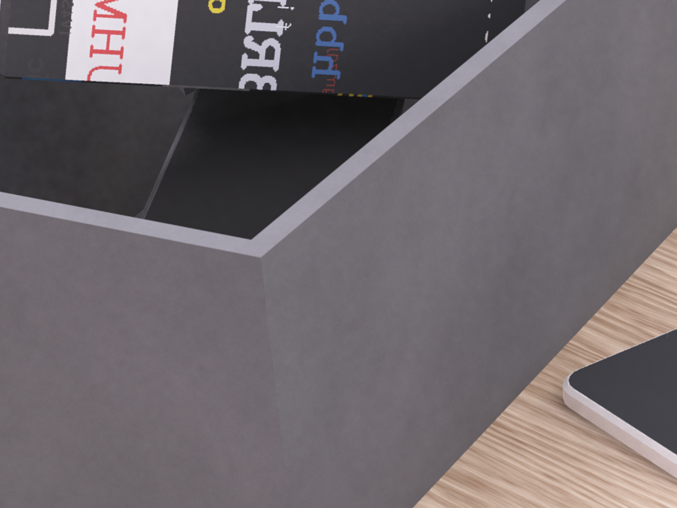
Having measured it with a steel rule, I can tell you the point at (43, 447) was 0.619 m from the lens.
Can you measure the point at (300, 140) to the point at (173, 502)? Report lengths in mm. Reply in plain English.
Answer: I get 134 millimetres.
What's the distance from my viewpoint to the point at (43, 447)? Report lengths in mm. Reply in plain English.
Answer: 619 millimetres, going by the figure you gave.
